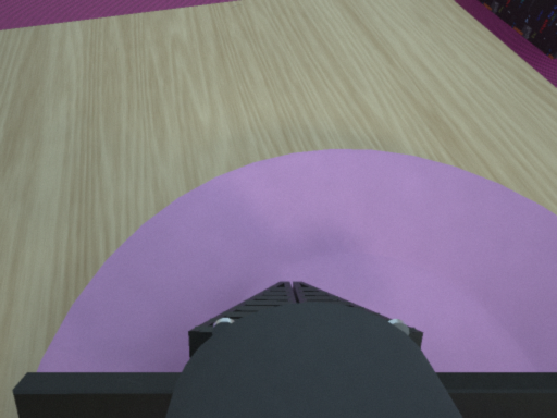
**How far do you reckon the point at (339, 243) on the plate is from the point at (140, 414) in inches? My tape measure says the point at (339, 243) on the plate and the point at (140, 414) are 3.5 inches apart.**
3.5 inches

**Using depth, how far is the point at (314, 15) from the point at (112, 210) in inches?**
7.6 inches

